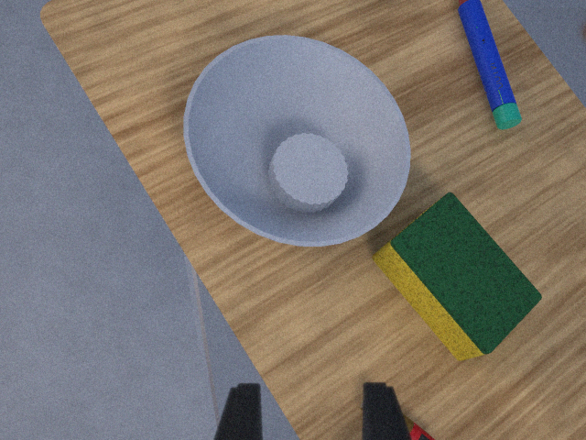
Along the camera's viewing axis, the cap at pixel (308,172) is 39.7 centimetres out.
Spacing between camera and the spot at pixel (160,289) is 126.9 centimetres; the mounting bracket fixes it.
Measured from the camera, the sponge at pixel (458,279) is 38 centimetres away.
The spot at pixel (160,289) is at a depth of 126.9 centimetres.
